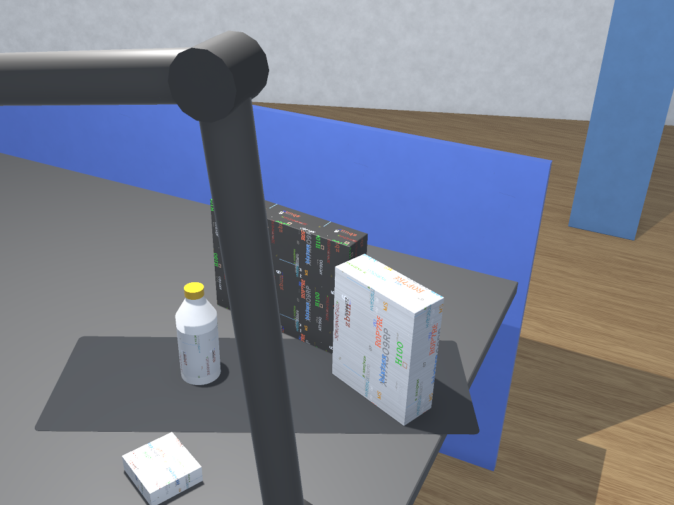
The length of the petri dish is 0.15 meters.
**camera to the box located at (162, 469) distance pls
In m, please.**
0.968

